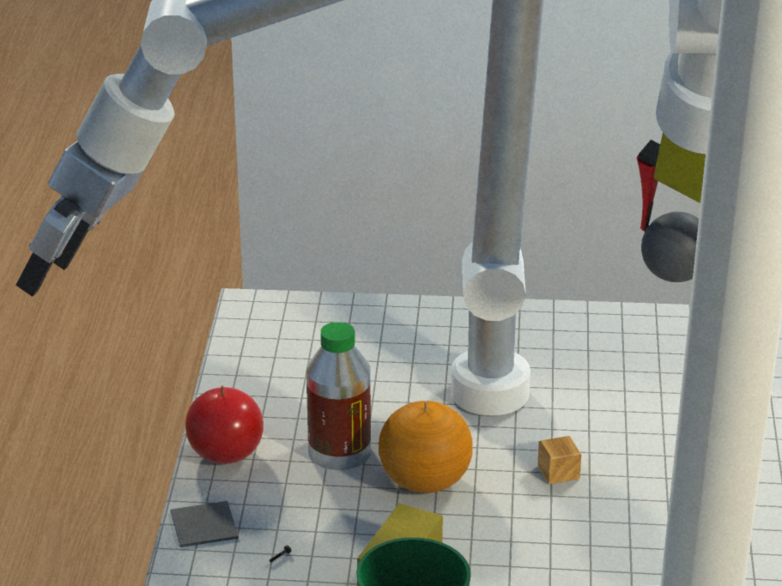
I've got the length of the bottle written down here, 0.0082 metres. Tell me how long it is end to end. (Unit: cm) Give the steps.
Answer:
0.0082 metres can't be right, so I'll go by the picture.
Distance: about 187.2 cm
Opposite edges: (338, 322), (338, 469)
Size in the image = 469 - 322 = 147 px
Focal length: about 2120 px
True size = distance * size in the image / focal length = 187.2 * 147 / 2120 = 13.0 cm
